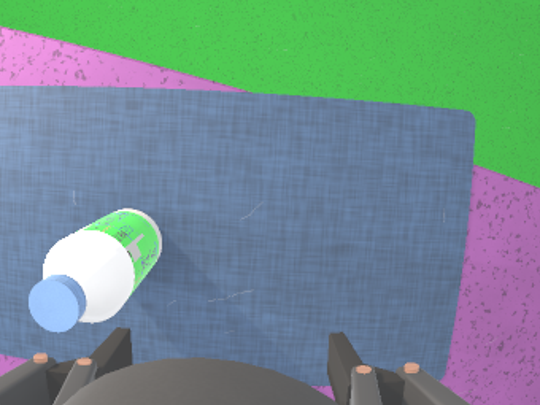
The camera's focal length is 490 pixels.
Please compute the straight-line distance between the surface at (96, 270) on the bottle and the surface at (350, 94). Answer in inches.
39.1 inches
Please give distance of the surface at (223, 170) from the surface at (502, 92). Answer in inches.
41.5 inches
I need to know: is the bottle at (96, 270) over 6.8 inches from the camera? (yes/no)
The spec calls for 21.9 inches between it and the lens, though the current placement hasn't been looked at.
yes
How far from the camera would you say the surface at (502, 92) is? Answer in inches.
46.6 inches
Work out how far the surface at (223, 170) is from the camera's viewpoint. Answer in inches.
16.2 inches
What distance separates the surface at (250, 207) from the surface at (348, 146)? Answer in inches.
3.9 inches
